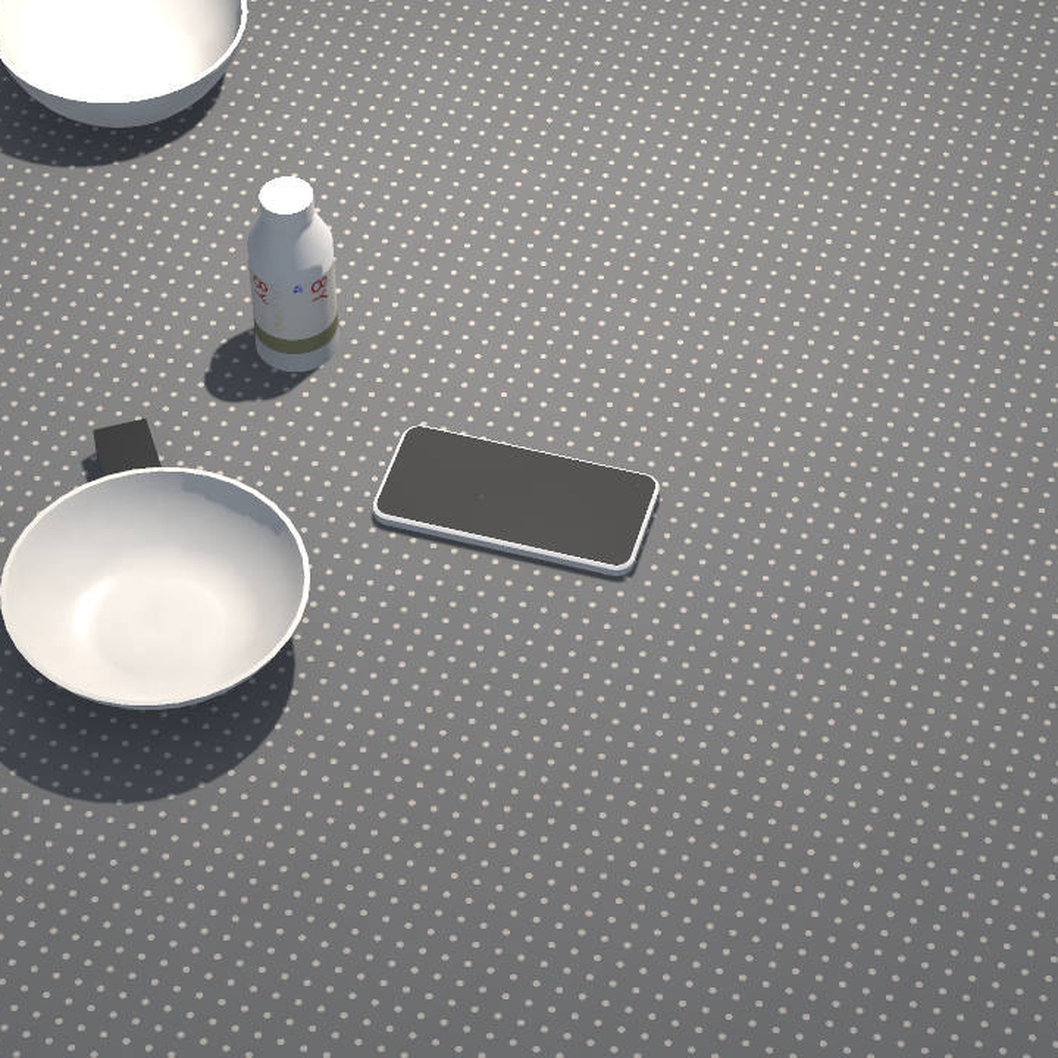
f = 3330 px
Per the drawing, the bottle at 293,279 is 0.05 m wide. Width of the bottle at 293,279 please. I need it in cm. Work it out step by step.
Real size = 5.0 cm (your figure)
Answer: 5.0 cm
